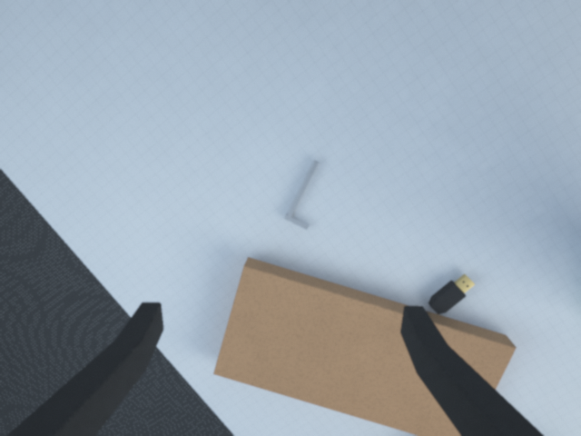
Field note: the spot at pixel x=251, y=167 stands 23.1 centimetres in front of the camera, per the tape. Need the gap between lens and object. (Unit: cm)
23.1 cm
